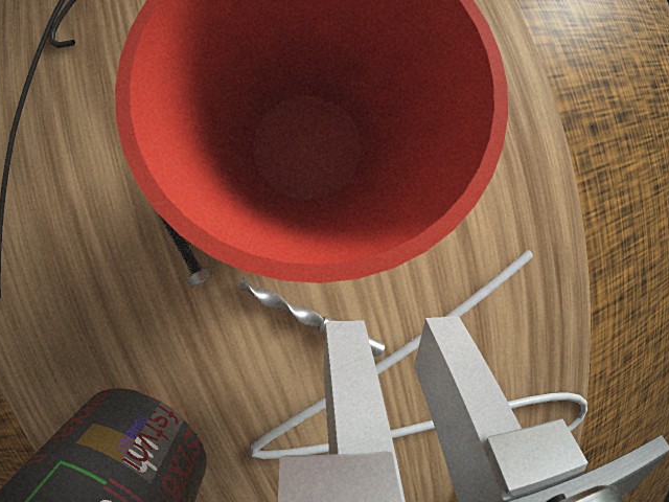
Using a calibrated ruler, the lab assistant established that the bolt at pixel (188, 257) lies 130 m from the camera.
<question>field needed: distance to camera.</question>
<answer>It looks closer to 132 millimetres, so I'd double-check that 130 m.</answer>
